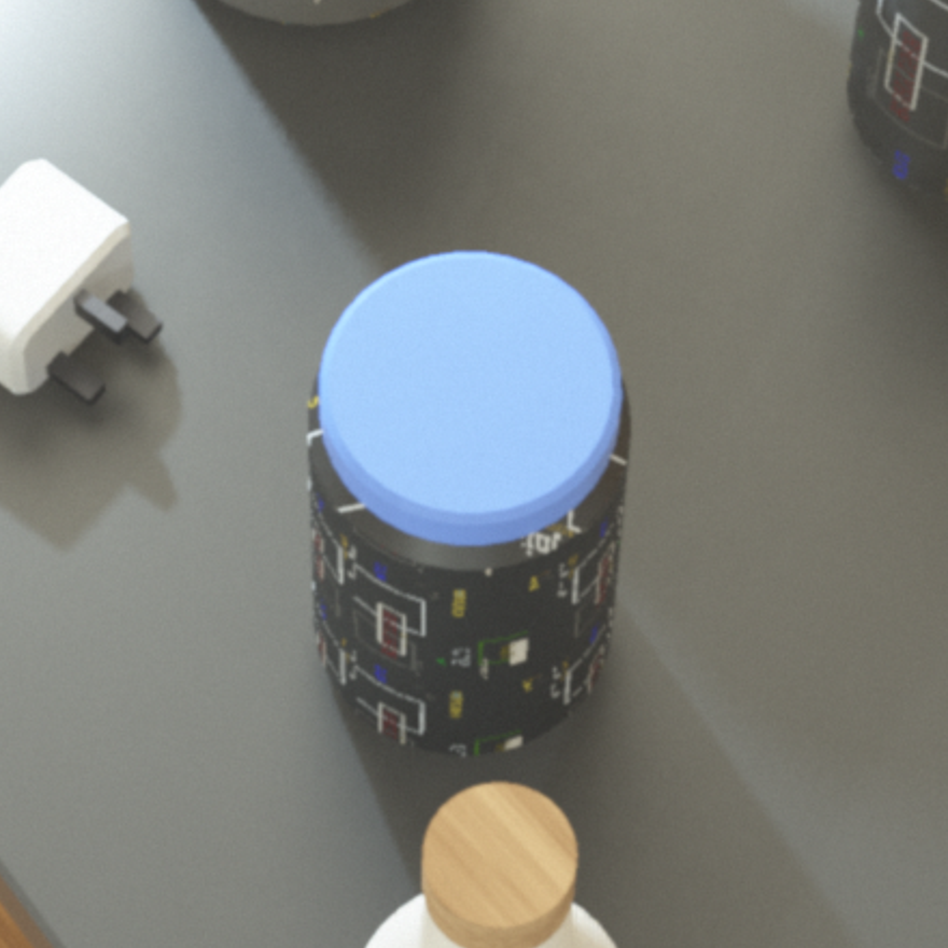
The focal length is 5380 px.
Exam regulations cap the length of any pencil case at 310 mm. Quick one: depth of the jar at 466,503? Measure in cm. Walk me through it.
Real size ≈ 7.0 cm
Edge pixels: (311, 503), (623, 503)
Size in the image = 623 - 311 = 312 px
Depth = focal length * real size / size in the image = 5380 * 7.0 / 312 = 120.7 cm
